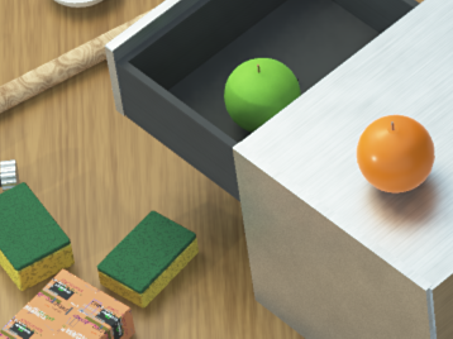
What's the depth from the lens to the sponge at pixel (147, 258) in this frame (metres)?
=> ~3.7 meters
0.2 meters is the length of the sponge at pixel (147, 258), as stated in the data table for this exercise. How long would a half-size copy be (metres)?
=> 0.1 meters
